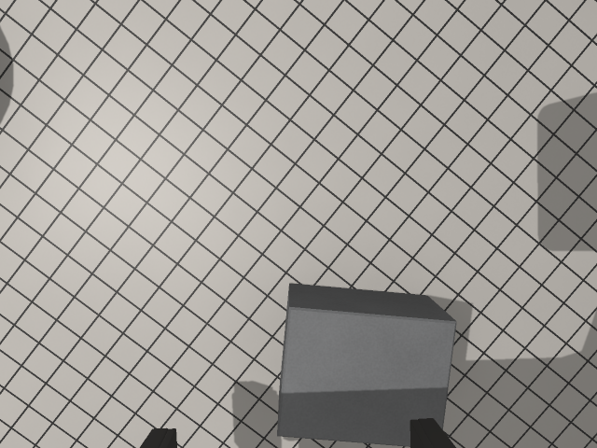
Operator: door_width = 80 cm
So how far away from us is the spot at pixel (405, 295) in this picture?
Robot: The distance from the camera to the spot at pixel (405, 295) is 20.4 cm.
